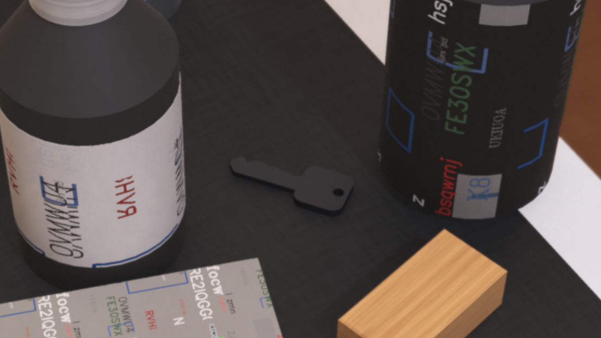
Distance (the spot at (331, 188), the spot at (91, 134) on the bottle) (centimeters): 11.6
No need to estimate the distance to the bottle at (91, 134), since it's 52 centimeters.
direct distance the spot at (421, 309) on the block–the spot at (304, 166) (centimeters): 9.7
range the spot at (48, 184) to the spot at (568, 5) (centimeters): 18.4
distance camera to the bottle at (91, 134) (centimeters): 52
